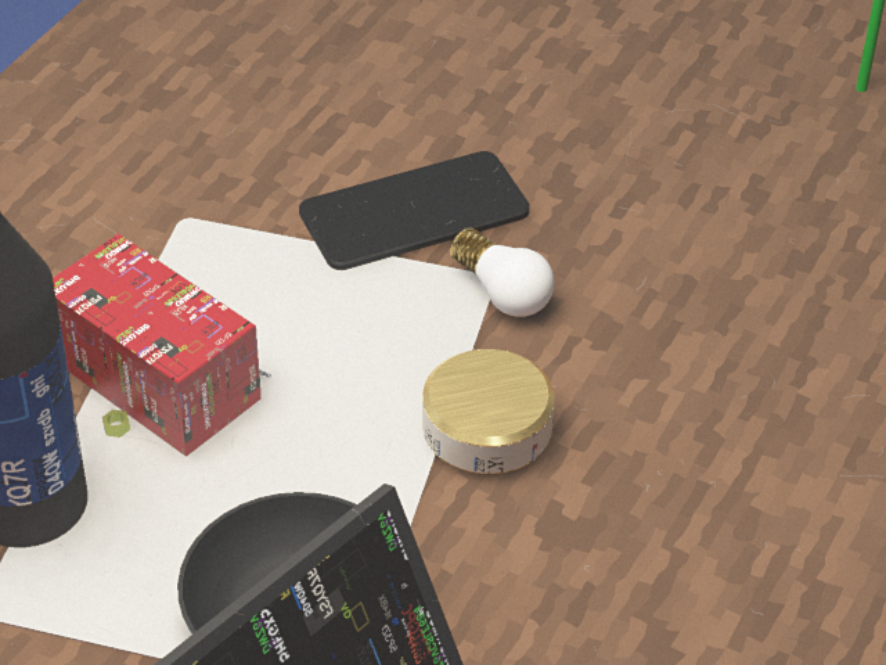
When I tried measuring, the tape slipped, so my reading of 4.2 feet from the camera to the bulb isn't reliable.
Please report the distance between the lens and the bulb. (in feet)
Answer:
4.6
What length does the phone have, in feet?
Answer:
0.5
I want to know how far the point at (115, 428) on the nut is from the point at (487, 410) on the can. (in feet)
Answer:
0.8
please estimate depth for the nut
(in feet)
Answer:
4.4
